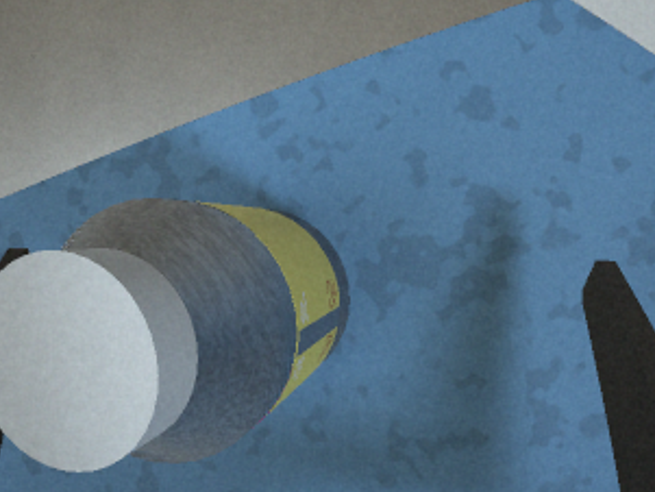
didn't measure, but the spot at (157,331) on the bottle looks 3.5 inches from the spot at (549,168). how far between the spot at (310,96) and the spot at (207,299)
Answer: roughly 3.5 inches
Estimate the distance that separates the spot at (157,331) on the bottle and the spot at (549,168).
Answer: roughly 4.5 inches
